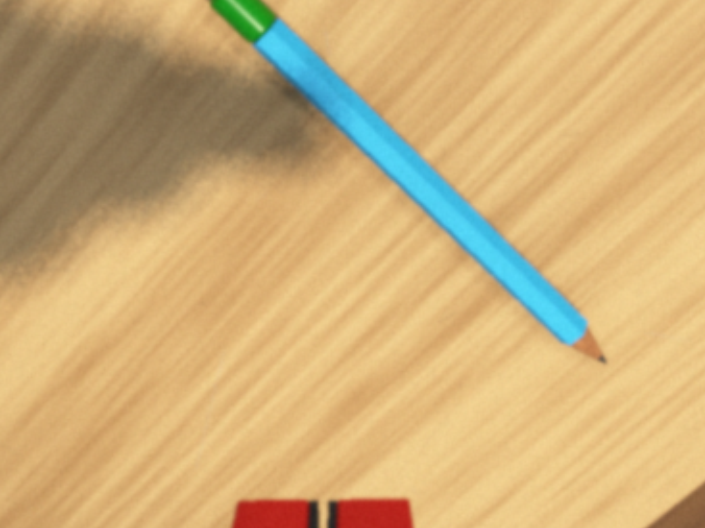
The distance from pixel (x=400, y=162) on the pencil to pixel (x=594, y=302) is 0.061 m.
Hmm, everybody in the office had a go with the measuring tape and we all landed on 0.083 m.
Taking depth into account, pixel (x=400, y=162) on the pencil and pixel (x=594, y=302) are 0.083 m apart.
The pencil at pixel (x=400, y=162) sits 0.322 m from the camera.
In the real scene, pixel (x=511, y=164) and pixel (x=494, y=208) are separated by 0.015 m, point to point.
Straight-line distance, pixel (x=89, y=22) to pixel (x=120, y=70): 0.016 m.
